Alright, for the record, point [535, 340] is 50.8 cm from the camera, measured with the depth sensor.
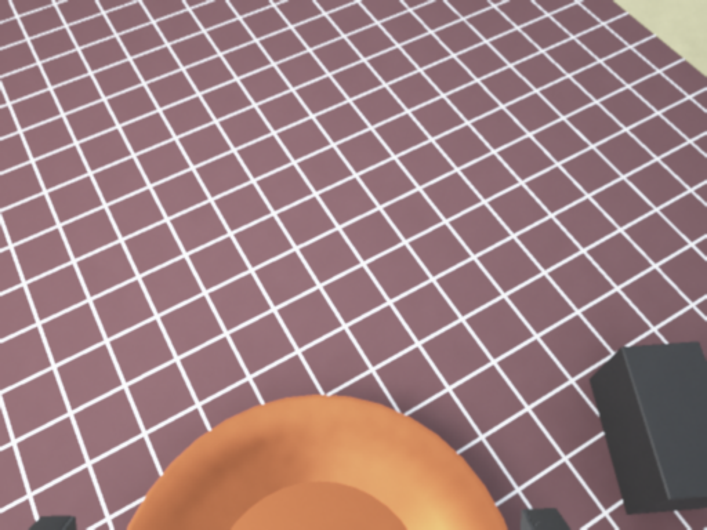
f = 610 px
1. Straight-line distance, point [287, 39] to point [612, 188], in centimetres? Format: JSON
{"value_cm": 38.7}
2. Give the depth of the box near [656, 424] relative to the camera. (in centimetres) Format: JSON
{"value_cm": 40.2}
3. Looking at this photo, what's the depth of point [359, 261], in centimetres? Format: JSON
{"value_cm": 54.6}
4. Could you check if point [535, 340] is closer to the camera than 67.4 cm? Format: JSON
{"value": true}
